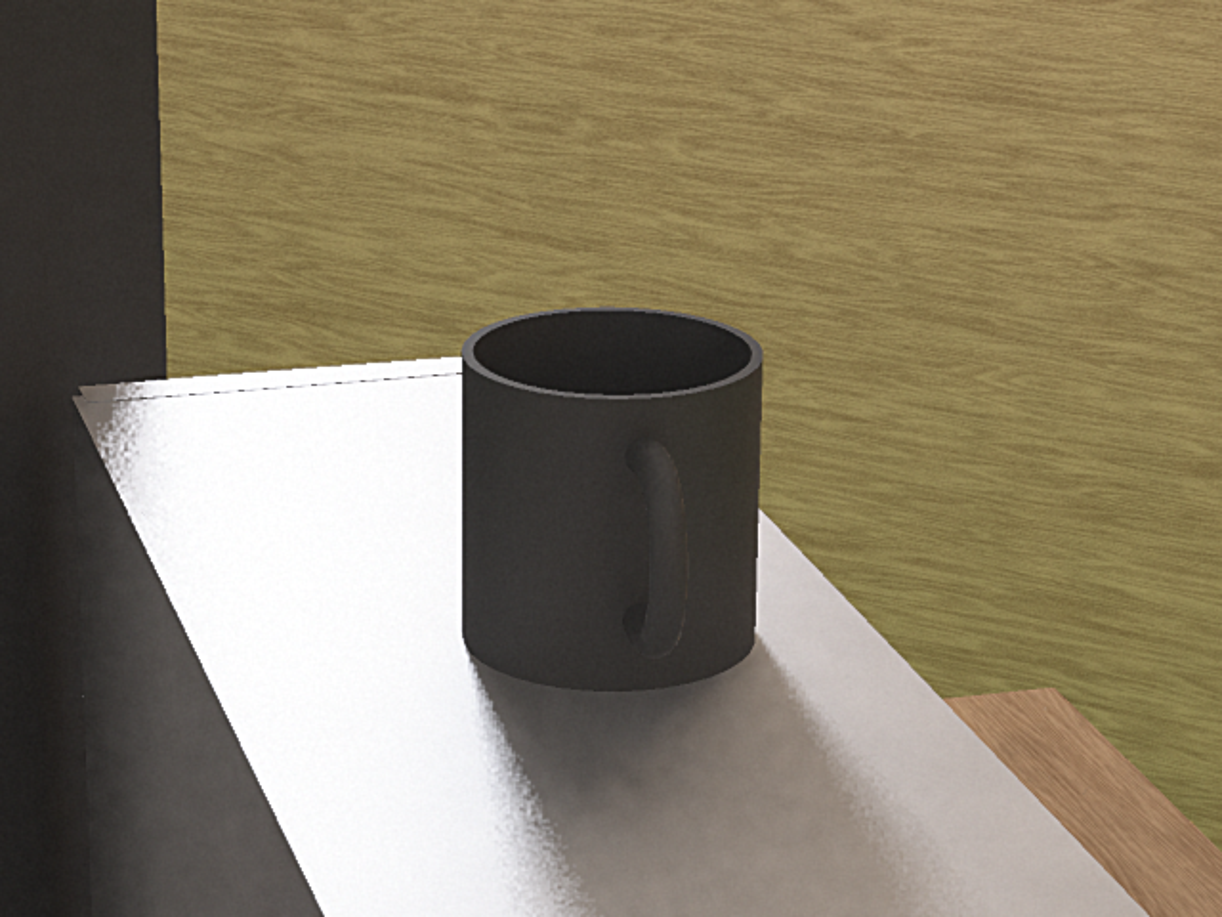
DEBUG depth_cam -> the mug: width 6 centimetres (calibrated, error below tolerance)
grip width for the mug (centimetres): 6
